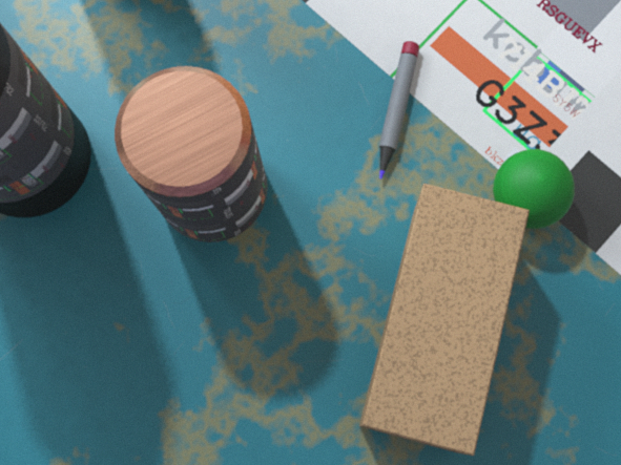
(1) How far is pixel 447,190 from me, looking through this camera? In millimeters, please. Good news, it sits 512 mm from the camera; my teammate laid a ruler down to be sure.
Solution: 512
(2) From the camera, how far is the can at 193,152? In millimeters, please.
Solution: 463
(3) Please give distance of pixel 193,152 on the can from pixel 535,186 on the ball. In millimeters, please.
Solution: 194
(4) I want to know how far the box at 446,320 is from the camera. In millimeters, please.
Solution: 498
